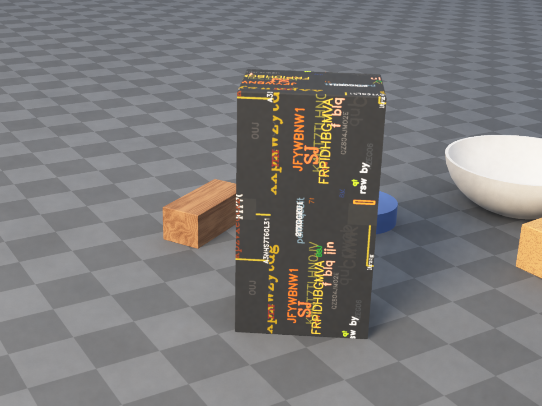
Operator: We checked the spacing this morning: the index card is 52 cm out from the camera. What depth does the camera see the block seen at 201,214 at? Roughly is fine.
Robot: 70 cm
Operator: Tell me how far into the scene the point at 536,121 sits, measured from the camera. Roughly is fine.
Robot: 109 cm
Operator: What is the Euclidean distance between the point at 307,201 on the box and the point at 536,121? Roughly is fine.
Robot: 65 cm
